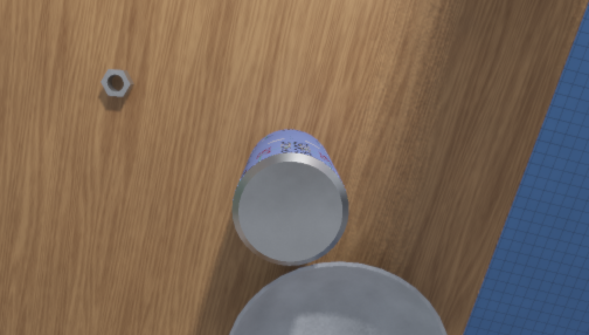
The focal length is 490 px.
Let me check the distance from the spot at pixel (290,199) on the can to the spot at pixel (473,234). 20.4 centimetres
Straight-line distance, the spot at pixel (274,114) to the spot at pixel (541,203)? 110.3 centimetres
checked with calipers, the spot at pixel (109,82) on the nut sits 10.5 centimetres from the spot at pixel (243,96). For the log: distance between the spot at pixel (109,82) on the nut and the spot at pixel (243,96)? 10.5 centimetres
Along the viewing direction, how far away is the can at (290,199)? 27.6 centimetres
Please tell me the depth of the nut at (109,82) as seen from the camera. 37.9 centimetres
